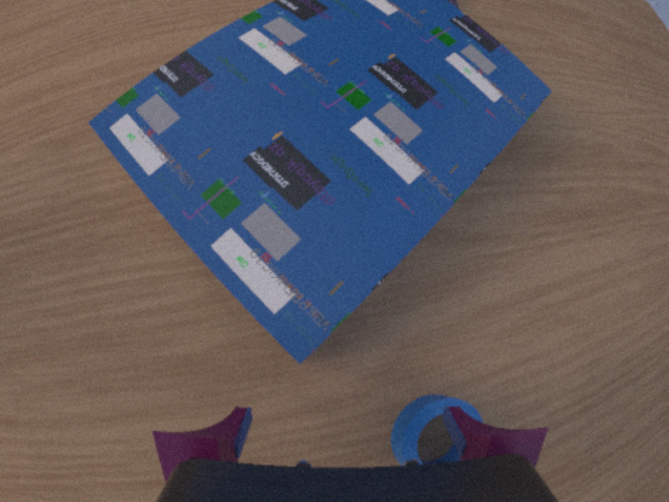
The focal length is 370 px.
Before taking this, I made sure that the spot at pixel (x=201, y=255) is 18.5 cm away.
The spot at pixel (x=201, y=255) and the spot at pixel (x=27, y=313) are 14.9 cm apart.
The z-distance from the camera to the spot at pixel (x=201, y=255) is 18.5 cm.
